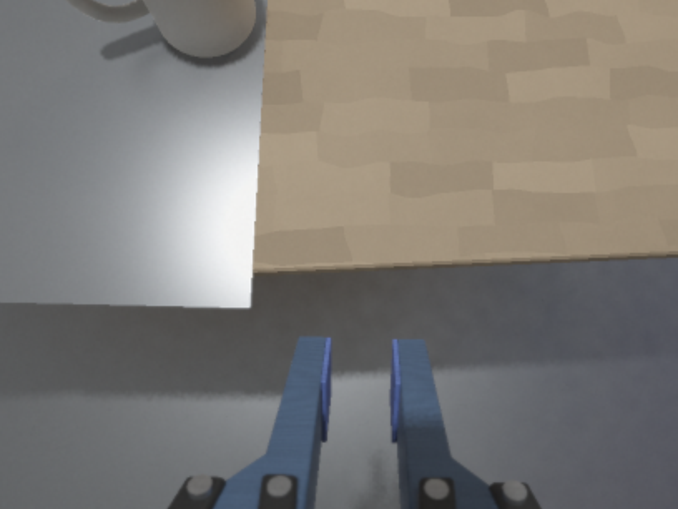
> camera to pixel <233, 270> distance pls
0.34 metres
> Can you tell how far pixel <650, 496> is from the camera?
1.04 metres
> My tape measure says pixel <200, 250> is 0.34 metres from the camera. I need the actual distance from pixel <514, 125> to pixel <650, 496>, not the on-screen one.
1.02 metres
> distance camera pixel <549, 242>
0.35 metres
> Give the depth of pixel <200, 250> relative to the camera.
0.34 metres
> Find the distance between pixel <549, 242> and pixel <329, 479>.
0.83 metres
